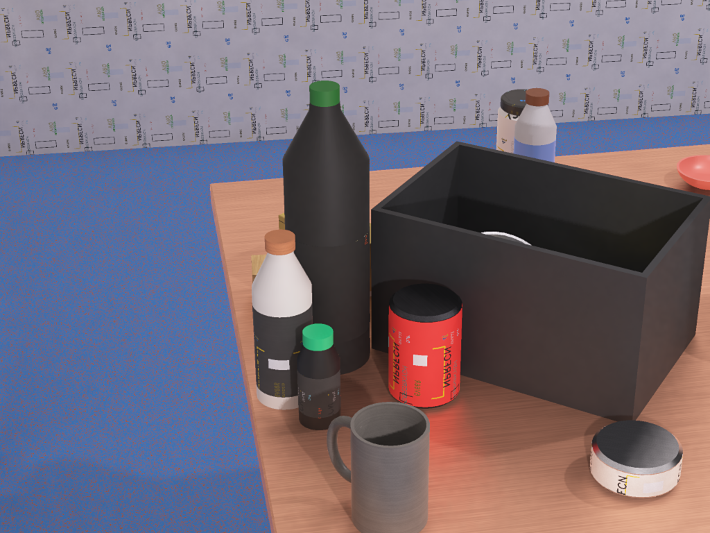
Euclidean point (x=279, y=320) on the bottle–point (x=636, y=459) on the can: 1.2 feet
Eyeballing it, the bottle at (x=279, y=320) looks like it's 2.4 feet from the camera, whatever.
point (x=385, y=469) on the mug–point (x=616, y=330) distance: 1 foot
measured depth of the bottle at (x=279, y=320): 4.7 feet
